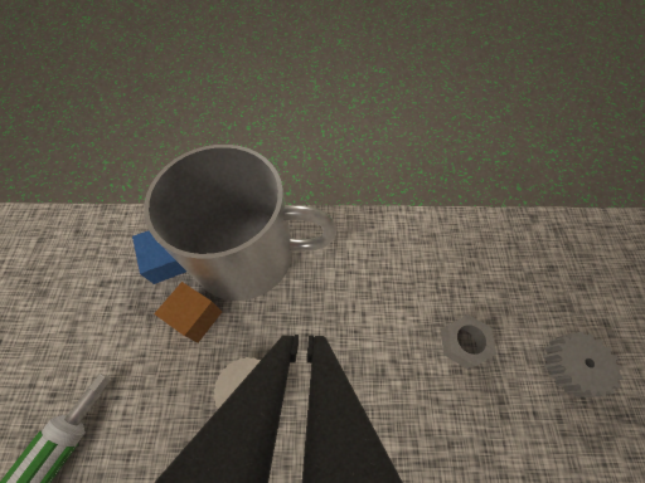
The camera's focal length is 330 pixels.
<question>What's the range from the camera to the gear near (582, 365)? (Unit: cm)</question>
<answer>23.1</answer>
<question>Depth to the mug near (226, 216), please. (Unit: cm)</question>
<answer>30.1</answer>
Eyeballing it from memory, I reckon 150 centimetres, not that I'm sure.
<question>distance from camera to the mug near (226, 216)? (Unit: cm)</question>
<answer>30.1</answer>
